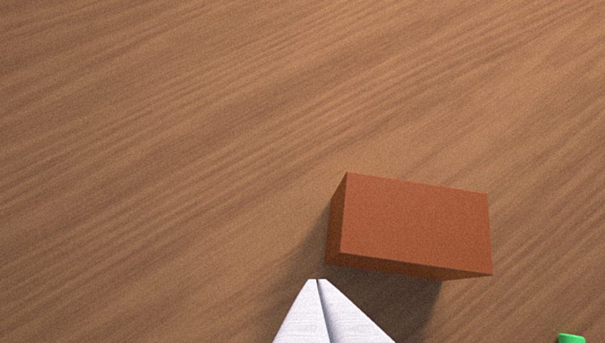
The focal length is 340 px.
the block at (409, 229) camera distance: 182 mm.
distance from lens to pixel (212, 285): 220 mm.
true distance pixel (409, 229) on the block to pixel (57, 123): 256 mm.
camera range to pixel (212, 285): 220 mm.
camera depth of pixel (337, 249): 184 mm.
